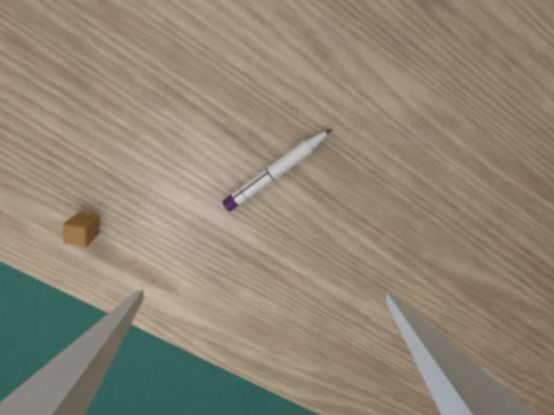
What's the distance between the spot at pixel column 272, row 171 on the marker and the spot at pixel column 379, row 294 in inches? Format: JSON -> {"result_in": 8.9}
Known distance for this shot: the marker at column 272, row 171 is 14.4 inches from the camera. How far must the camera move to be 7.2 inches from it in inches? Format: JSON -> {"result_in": 7.2}
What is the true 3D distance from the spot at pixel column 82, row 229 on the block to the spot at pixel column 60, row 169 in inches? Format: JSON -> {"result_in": 3}
